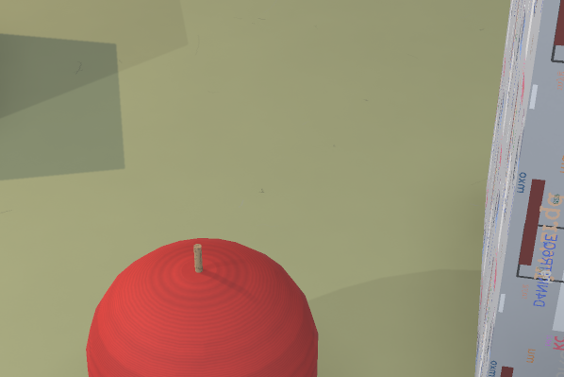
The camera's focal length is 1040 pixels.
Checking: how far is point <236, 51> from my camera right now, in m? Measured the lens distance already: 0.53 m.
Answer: 0.53 m
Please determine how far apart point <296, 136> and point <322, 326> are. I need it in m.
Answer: about 0.122 m
